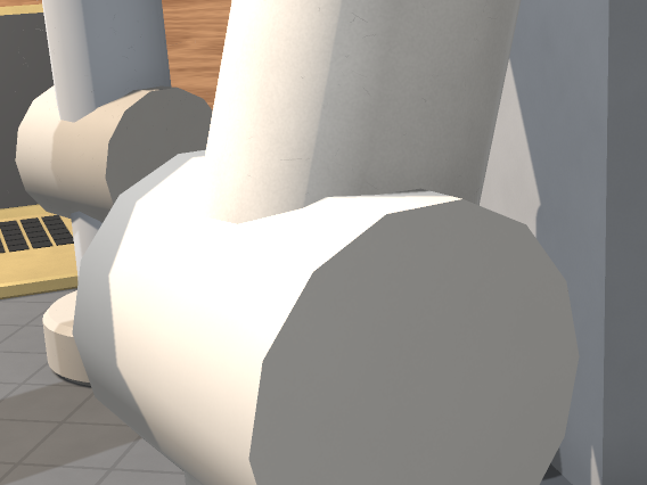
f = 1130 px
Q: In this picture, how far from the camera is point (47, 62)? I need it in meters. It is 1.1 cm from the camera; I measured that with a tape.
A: 1.1 cm can't be right. It looks like about 1.078 m.
